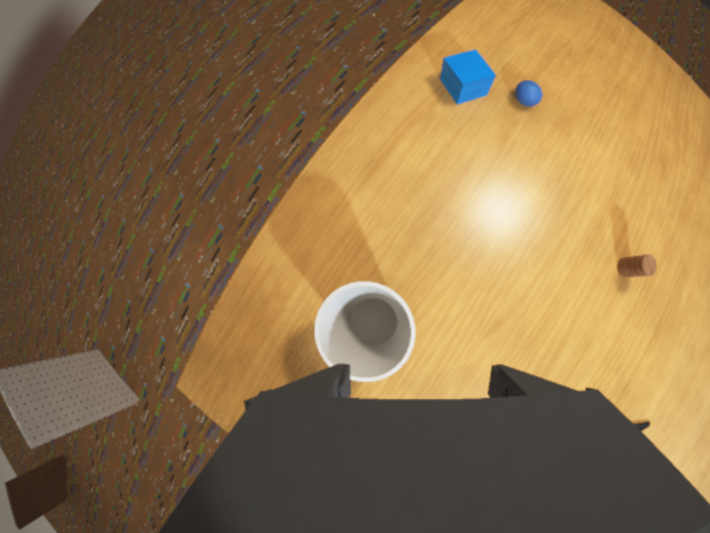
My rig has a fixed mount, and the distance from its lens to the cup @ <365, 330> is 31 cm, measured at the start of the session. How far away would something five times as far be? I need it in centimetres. 155 cm
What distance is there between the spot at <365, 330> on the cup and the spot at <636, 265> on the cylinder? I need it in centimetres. 29.8 cm
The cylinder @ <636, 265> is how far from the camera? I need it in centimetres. 24 cm
